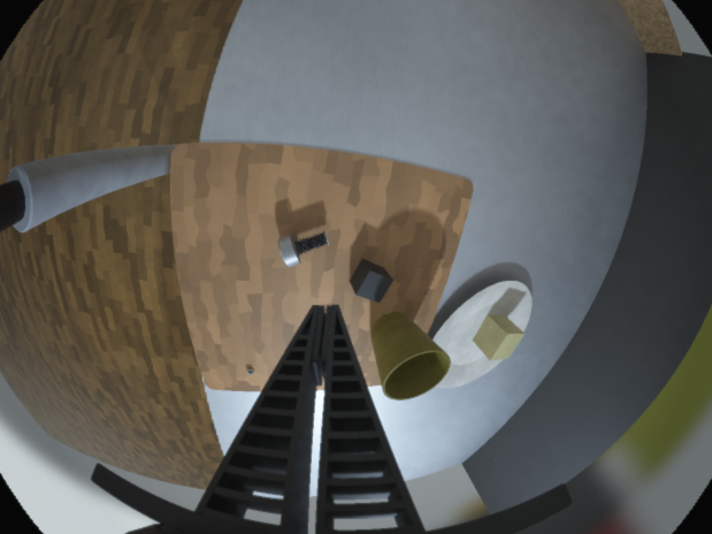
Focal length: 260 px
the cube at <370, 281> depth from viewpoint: 26.3 cm.
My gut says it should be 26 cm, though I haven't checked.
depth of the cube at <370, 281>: 26.3 cm.
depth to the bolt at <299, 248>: 23.8 cm.
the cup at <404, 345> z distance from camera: 26.2 cm.
